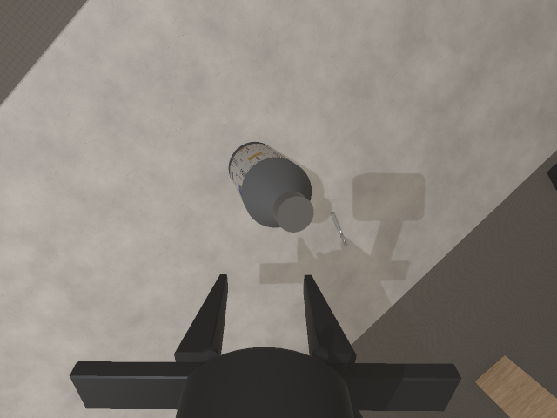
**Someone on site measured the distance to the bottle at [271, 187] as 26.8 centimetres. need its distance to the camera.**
26.8 centimetres.

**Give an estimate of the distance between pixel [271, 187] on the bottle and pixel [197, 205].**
Approx. 16 centimetres.

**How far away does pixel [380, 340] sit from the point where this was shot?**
Approx. 163.3 centimetres.

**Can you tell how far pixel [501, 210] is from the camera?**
Approx. 154.9 centimetres.

